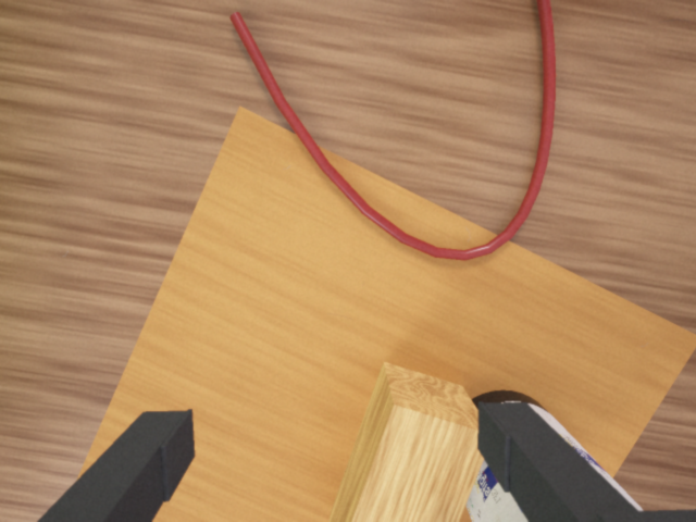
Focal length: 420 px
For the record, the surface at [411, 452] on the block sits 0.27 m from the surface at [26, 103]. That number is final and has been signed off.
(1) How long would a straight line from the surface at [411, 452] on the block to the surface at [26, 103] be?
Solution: 0.27 m
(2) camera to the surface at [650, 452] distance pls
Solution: 0.259 m
